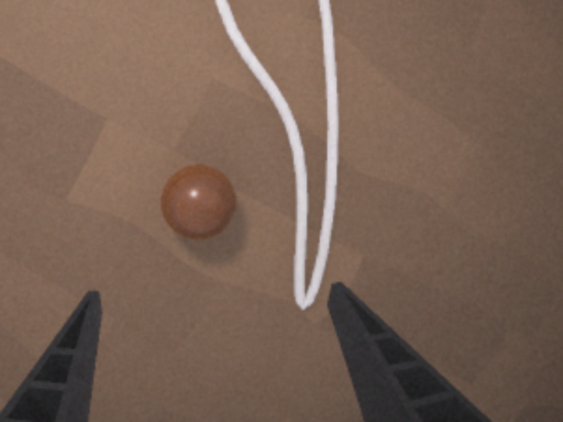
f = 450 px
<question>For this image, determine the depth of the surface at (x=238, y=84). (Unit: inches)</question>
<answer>That's 9.4 inches.</answer>
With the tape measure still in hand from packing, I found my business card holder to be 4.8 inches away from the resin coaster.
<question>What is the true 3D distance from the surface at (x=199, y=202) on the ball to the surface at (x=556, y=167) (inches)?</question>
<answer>Approximately 11.2 inches.</answer>
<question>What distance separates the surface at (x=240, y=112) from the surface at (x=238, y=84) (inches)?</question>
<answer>Around 0.6 inches.</answer>
